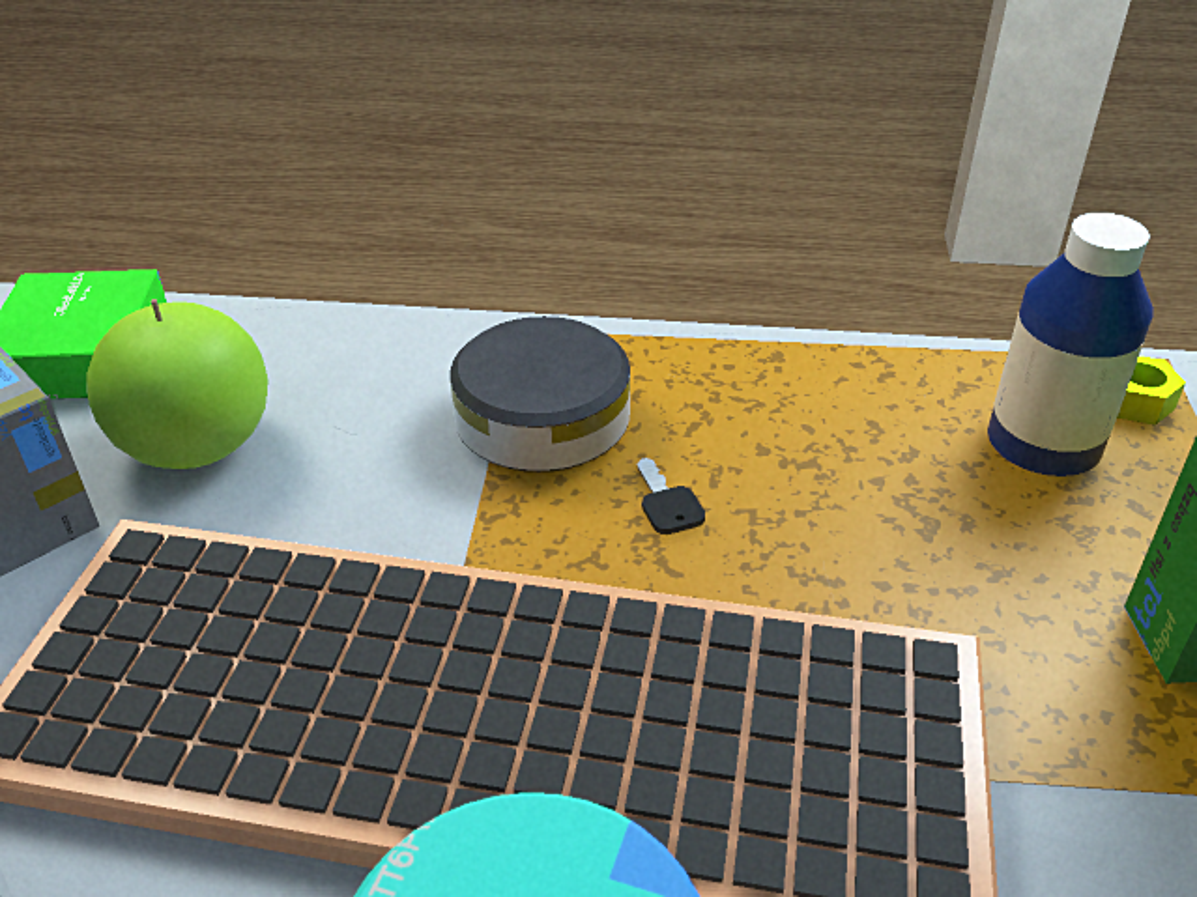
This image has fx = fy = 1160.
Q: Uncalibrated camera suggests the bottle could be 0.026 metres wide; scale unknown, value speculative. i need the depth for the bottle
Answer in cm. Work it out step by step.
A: True span ≈ 5.2 cm
Edges: (1016, 323), (1136, 363)
Apparent span = √((1136 − 1016)² + (363 − 323)²) = 126 px
Depth = focal length × true span / apparent span = 1160 × 5.2 / 126 = 47.9 cm
